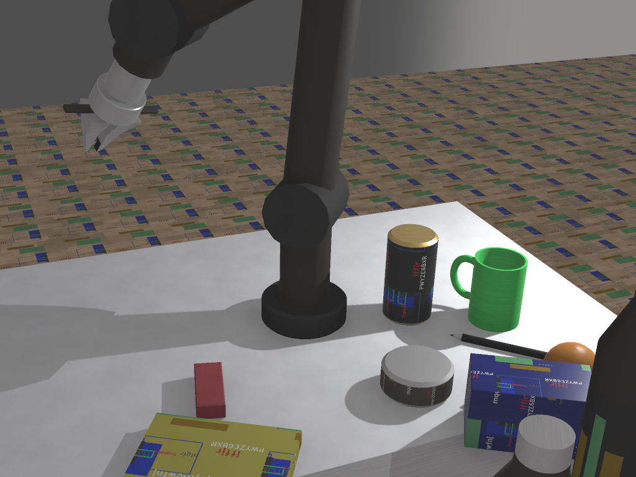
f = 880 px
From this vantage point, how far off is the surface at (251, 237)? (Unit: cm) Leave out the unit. 139.4
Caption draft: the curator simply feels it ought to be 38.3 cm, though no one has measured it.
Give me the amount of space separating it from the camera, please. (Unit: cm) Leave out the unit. 139.4
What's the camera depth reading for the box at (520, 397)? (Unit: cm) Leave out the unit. 90.2
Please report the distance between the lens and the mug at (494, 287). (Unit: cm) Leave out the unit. 113.1
